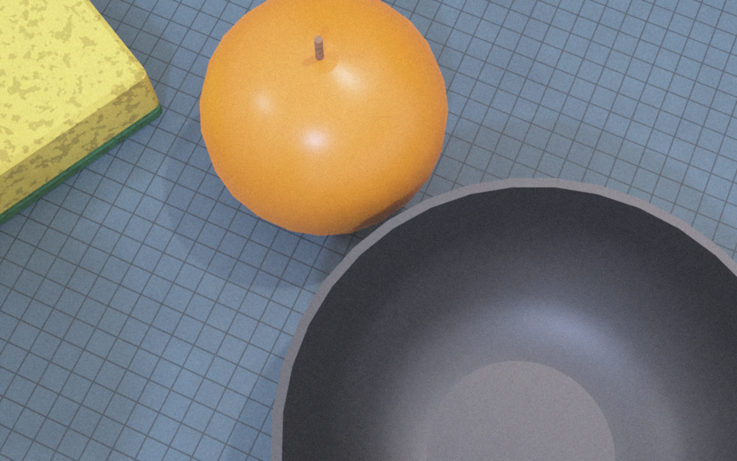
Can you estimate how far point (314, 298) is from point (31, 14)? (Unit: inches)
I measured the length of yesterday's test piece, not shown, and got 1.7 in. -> 5.9 in.
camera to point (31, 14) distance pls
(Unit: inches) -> 13.3 in.
